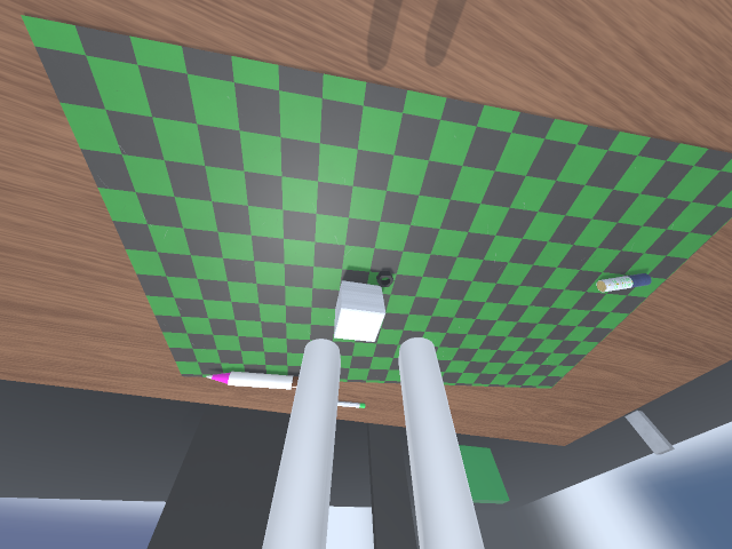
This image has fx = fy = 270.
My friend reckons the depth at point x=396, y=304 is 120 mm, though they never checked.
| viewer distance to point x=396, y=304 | 322 mm. |
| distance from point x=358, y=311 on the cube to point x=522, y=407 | 455 mm. |
